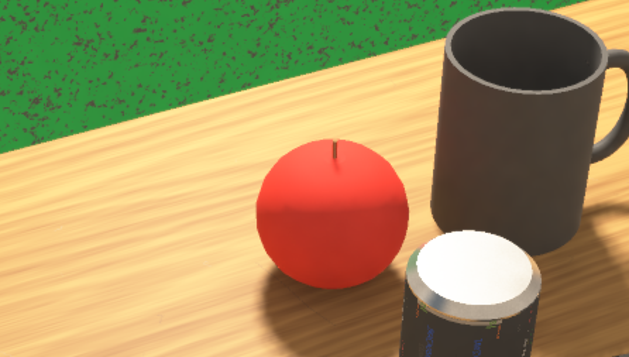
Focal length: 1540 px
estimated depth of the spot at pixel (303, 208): 75.8 centimeters.
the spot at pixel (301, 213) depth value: 75.9 centimeters.
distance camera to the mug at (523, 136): 77.9 centimeters.
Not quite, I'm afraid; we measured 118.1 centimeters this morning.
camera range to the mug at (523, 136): 118.1 centimeters.
